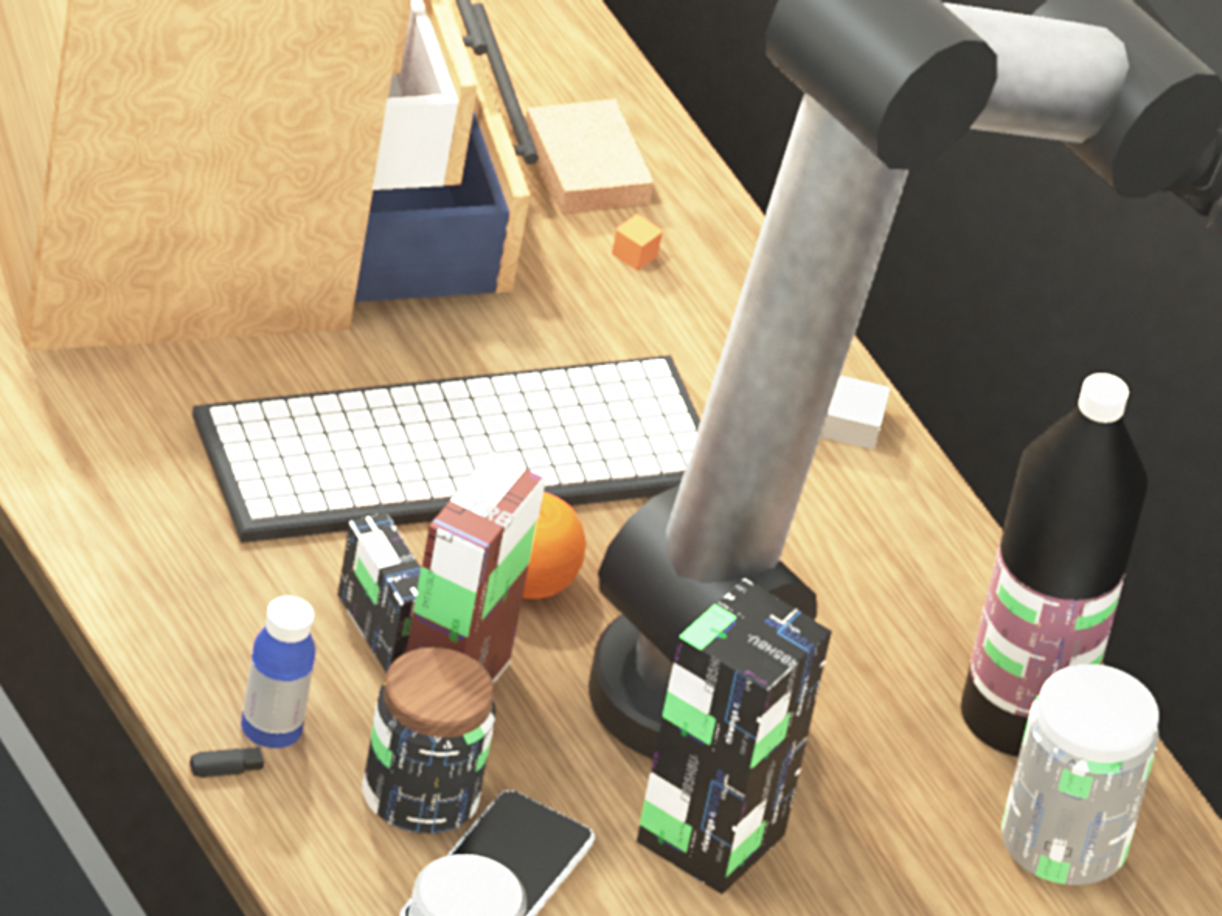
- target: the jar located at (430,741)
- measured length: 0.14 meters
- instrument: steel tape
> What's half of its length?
It works out to 0.07 meters.
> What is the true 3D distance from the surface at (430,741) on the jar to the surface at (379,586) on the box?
In the real scene, the surface at (430,741) on the jar and the surface at (379,586) on the box are separated by 0.2 meters, point to point.
